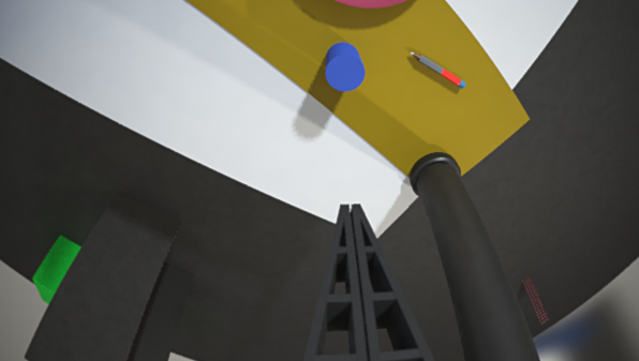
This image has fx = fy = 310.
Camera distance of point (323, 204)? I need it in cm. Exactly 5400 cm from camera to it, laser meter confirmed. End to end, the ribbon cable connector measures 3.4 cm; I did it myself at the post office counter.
I think there's been a mix-up: it looks like 56.1 cm, not 5400 cm.
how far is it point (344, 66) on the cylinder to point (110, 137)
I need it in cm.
Close to 170.8 cm.
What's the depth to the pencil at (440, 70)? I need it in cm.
It's roughly 39.2 cm from the lens.
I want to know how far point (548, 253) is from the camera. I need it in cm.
It's 210.6 cm away.
